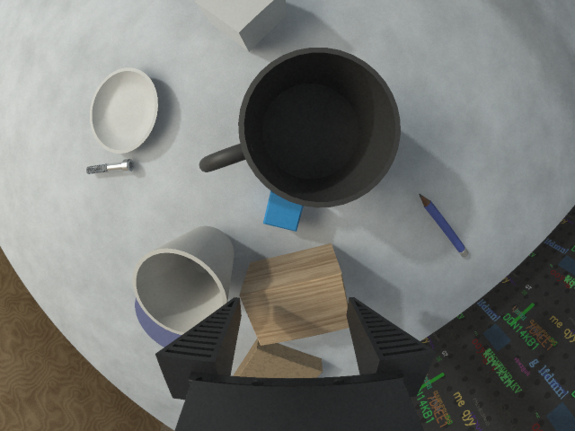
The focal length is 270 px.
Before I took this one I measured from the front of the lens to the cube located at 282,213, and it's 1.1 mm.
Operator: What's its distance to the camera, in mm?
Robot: Roughly 207 mm. The 1.1 mm figure must have the wrong number or unit.
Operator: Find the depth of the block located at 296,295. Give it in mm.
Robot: About 191 mm.
